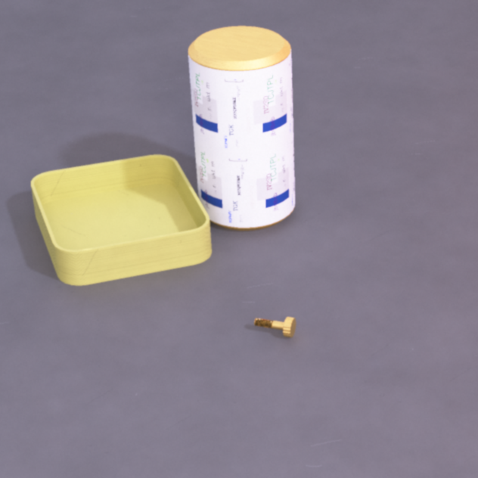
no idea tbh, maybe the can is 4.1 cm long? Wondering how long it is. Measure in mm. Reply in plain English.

The overall length of the can works out to 134 mm.

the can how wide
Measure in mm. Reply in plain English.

Width-wise, the can comes in at 65 mm.

